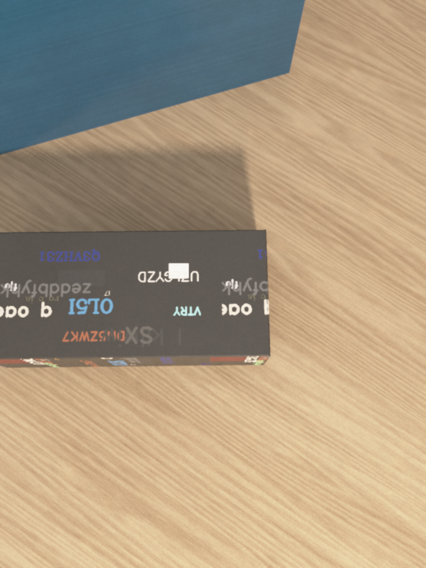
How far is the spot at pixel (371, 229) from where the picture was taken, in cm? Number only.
42
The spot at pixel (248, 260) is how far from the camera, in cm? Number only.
36
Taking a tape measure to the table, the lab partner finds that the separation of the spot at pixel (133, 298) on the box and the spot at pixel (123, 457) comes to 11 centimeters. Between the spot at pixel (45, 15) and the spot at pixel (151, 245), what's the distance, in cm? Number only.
14
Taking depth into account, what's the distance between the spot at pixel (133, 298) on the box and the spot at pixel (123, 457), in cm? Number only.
11
